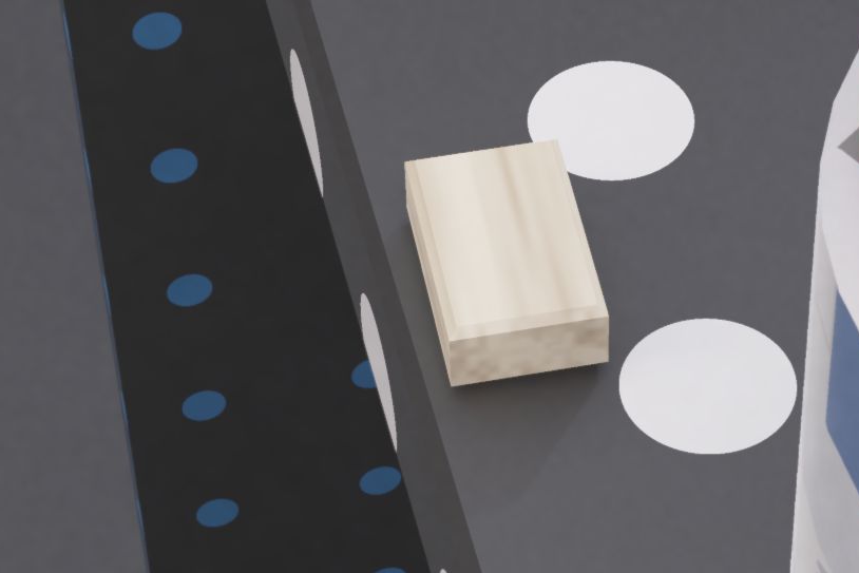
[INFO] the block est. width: 21 millimetres
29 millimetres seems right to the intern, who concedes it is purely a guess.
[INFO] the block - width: 21 millimetres
